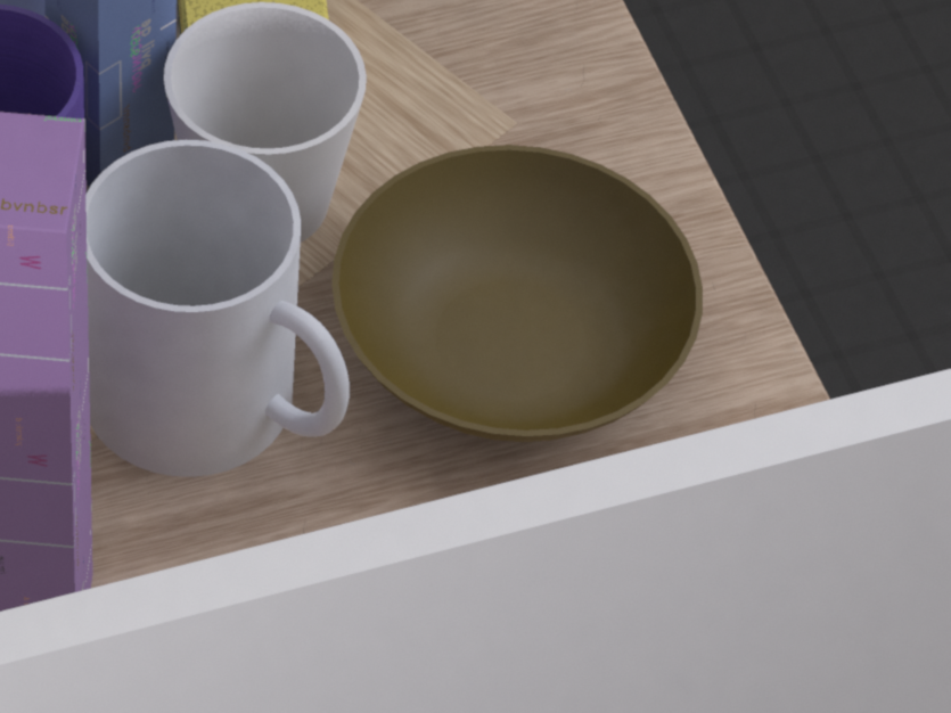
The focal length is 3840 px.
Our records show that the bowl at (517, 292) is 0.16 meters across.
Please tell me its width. 0.16 meters
